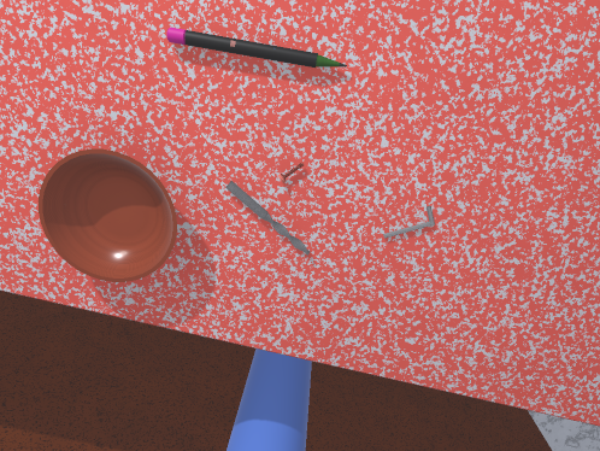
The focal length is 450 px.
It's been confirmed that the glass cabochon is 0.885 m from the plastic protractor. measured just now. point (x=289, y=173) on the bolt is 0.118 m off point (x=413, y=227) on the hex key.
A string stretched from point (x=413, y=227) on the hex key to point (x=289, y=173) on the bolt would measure 0.118 m.
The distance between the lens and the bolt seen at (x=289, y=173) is 0.379 m.
